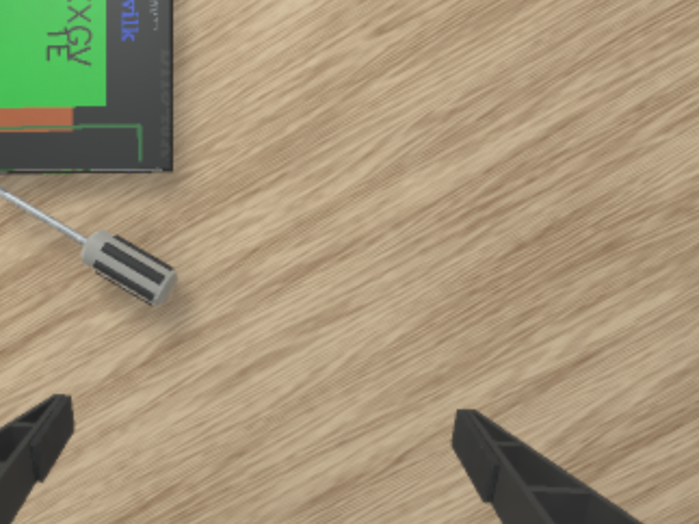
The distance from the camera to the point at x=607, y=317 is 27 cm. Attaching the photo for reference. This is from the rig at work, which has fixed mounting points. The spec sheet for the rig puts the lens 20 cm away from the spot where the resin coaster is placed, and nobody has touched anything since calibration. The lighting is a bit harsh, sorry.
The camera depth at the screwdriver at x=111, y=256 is 20 cm.
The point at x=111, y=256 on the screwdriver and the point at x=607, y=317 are 24 cm apart.
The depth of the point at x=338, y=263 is 25 cm.
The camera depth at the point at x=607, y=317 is 27 cm.
